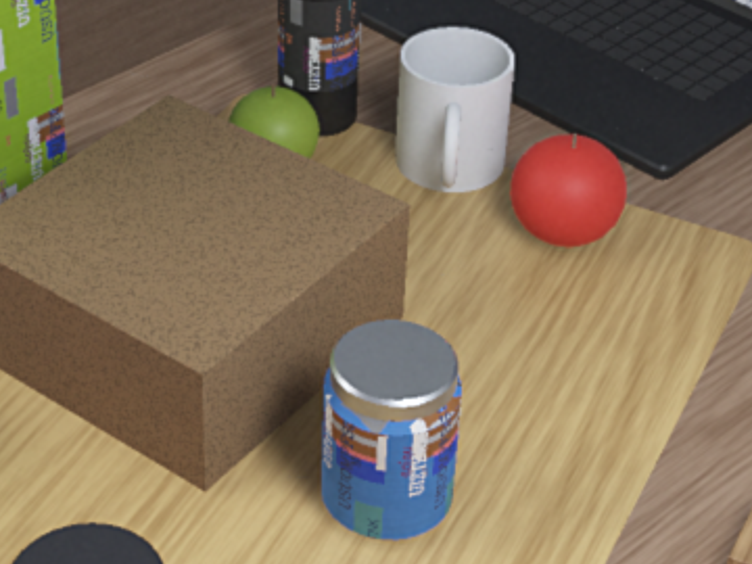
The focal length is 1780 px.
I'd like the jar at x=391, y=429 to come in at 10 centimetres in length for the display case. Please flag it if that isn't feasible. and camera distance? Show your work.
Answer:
Real size: about 12.0 cm
Edges: (387, 538), (395, 321)
Size in pixels = sqrt((395 - 387)^2 + (538 - 321)^2) = 217 px
Depth = focal length * real size / size in pixels = 1780 * 12.0 / 217 = 98.4 cm
